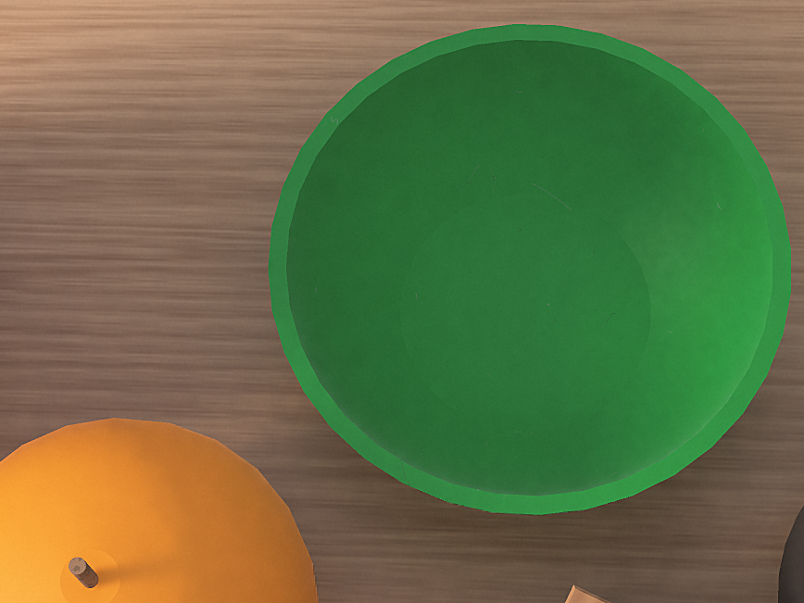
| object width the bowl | 8.5 centimetres |
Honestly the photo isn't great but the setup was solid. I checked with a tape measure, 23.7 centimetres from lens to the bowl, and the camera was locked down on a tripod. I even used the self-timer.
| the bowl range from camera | 23.7 centimetres |
